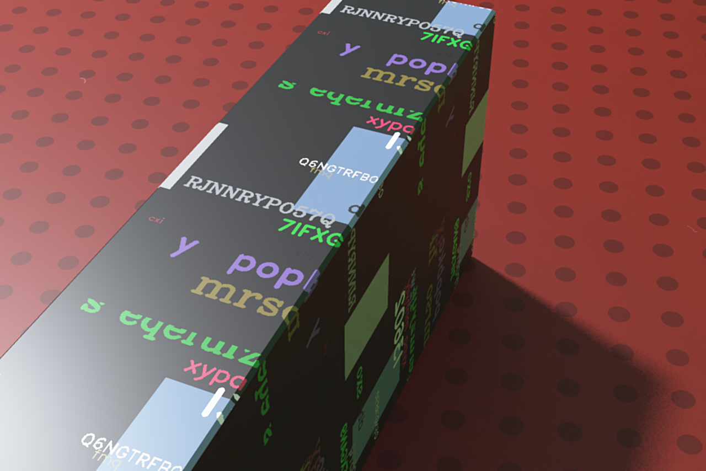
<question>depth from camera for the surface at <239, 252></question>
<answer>188mm</answer>
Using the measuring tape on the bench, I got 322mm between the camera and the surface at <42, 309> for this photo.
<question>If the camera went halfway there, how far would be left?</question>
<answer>161mm</answer>
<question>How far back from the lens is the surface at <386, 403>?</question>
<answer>282mm</answer>
